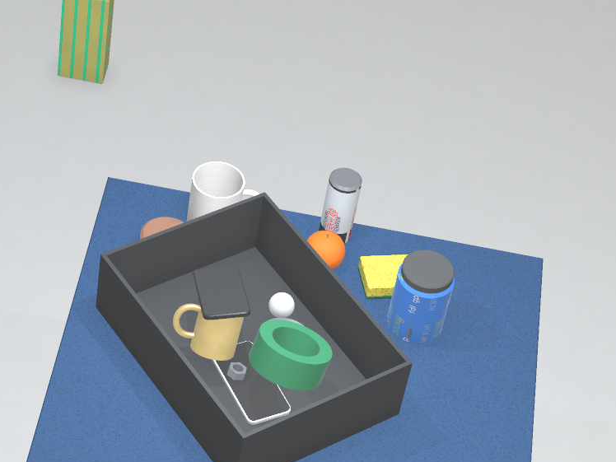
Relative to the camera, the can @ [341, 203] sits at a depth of 3.21 meters.
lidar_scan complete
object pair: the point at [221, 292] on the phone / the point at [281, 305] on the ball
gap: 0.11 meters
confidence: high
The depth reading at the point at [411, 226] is 4.68 meters.
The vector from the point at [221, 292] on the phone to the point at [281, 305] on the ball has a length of 0.11 meters.
